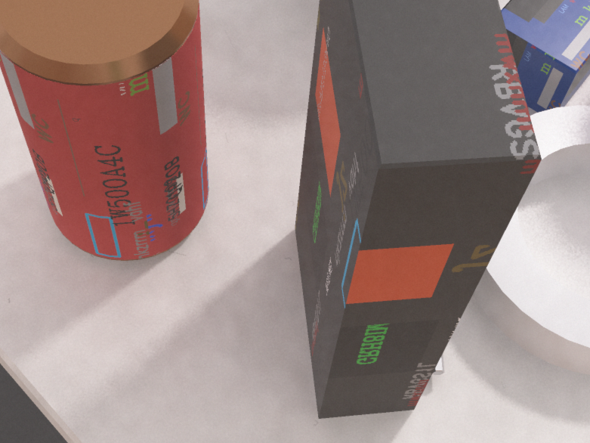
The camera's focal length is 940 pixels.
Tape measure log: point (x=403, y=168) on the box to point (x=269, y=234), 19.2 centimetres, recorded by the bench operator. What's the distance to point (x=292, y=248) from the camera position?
39 centimetres
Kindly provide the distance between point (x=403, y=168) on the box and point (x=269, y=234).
19.2 centimetres
